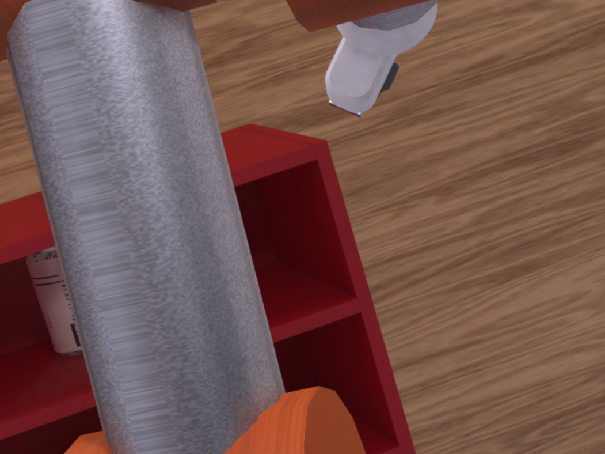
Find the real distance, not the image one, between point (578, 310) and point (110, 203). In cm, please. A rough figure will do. around 242 cm
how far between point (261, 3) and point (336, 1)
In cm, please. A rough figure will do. around 190 cm
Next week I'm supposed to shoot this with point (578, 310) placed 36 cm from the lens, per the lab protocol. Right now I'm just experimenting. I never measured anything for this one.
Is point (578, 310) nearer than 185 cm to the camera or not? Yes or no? no
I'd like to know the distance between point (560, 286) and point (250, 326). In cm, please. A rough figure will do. around 237 cm
